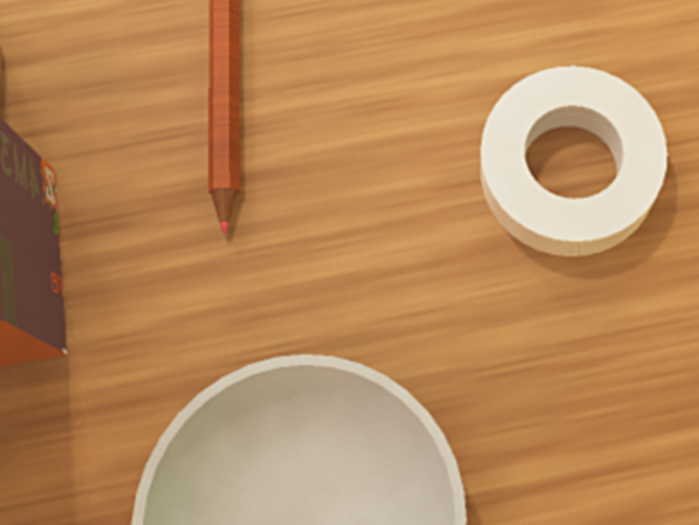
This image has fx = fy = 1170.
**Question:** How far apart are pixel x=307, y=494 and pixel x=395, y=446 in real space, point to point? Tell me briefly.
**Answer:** Taking depth into account, pixel x=307, y=494 and pixel x=395, y=446 are 31 millimeters apart.

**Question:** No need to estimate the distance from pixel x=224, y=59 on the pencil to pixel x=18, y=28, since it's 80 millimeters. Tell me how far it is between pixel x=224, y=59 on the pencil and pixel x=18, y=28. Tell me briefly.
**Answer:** Going straight from pixel x=224, y=59 on the pencil to pixel x=18, y=28 covers 80 millimeters.

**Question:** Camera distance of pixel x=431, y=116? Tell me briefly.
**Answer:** Along the camera's viewing axis, pixel x=431, y=116 is 408 millimeters out.

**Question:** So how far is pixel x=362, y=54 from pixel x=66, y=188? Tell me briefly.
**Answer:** The vector from pixel x=362, y=54 to pixel x=66, y=188 has a length of 112 millimeters.

